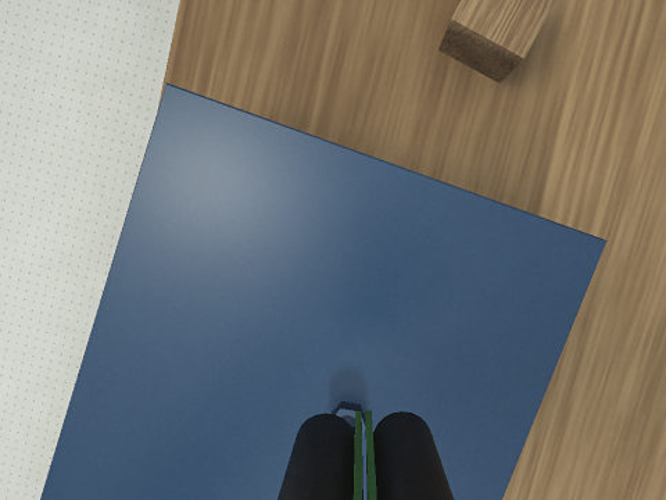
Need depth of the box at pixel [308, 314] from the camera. roughly 16.9 centimetres
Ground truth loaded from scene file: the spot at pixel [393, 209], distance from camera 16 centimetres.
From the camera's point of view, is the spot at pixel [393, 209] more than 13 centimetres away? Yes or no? yes
